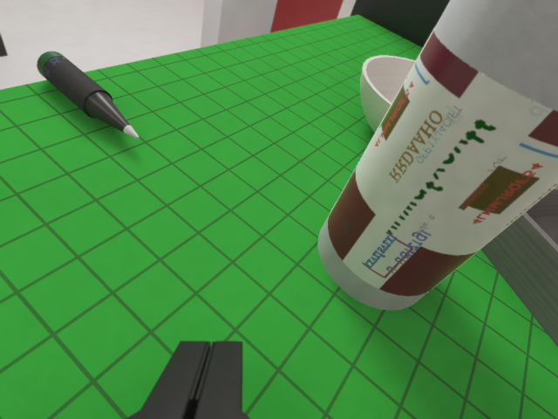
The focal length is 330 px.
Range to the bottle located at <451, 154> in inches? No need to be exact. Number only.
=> 4
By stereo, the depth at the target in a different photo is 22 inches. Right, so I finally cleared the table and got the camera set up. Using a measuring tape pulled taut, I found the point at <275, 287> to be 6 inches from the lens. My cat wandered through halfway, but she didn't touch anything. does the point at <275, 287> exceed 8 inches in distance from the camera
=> no
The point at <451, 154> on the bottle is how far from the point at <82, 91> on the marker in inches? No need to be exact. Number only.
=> 7
